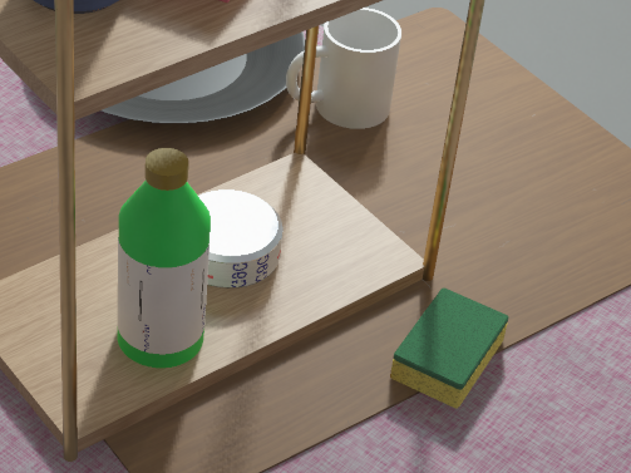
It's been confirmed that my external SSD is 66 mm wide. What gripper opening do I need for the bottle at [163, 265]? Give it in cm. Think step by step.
Distance from the camera: about 113.7 cm
Edges: (118, 257), (208, 258)
Span in pixels = sqrt((208 - 118)^2 + (258 - 257)^2) = 90 px
Focal length: about 1610 px
True span = distance from the camera * span in pixels / focal length = 113.7 * 90 / 1610 = 6.4 cm
